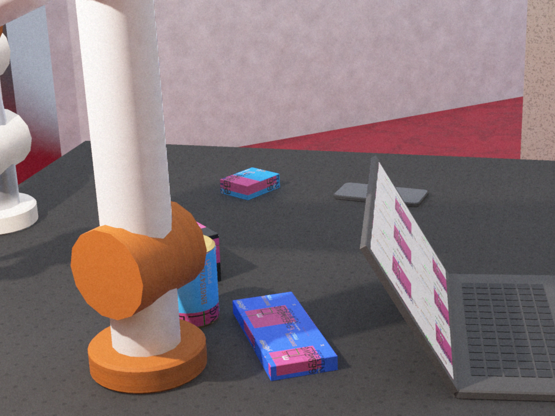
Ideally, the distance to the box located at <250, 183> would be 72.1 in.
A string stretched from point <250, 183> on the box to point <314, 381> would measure 26.5 in.
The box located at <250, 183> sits 73 in from the camera.
